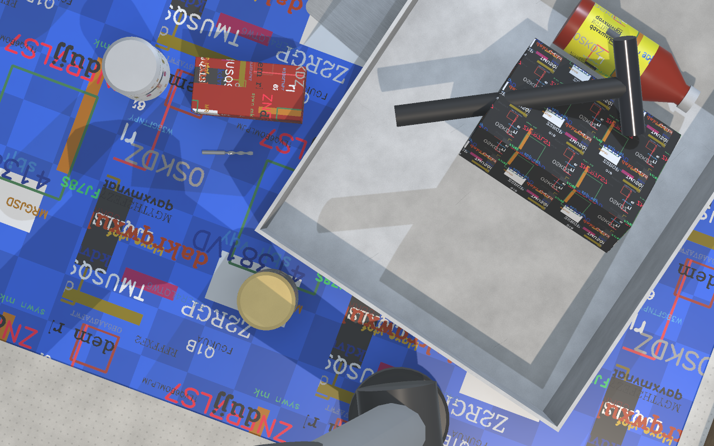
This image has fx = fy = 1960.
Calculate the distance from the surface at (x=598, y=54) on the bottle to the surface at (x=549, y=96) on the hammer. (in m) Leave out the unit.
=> 0.09
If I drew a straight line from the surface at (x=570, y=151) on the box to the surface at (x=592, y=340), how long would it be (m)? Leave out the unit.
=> 0.24
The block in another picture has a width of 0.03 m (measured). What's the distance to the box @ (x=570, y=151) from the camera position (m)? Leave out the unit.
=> 2.2
